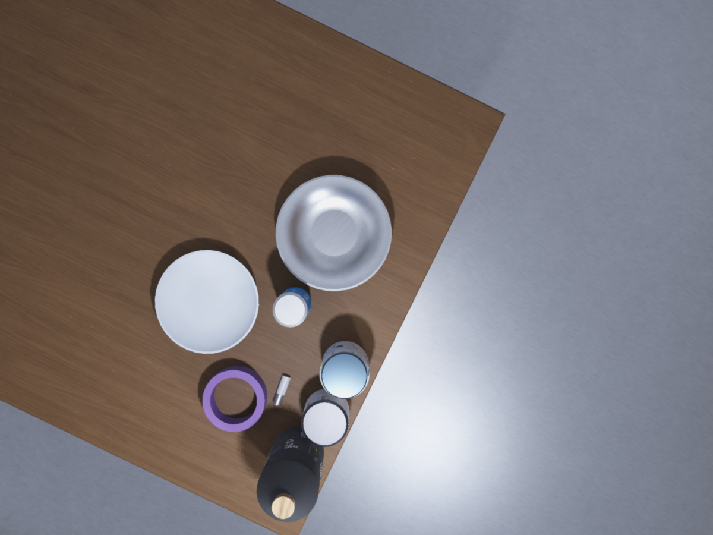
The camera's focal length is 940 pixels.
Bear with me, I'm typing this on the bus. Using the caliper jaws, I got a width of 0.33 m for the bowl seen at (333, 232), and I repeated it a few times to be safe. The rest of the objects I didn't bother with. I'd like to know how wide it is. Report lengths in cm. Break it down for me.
Actual size: about 33.0 cm (your figure)
Answer: 33.0 cm
